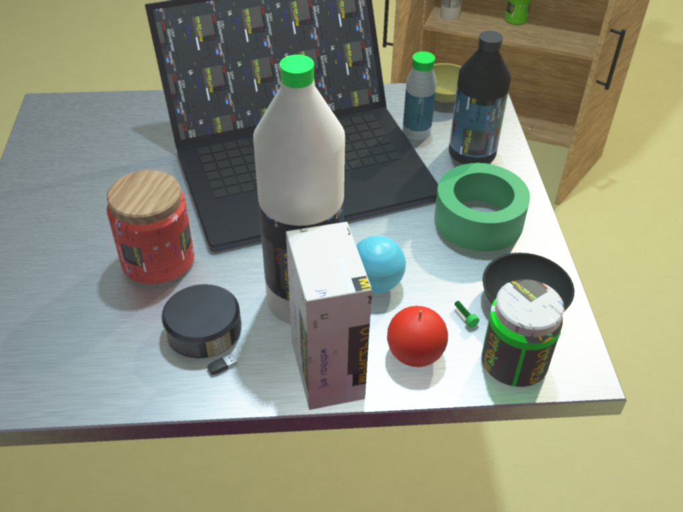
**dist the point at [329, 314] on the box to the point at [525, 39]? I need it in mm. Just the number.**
1792

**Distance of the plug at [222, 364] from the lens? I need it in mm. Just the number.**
846

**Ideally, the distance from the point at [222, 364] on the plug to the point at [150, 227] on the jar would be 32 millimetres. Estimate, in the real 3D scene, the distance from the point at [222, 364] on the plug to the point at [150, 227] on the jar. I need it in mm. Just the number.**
171

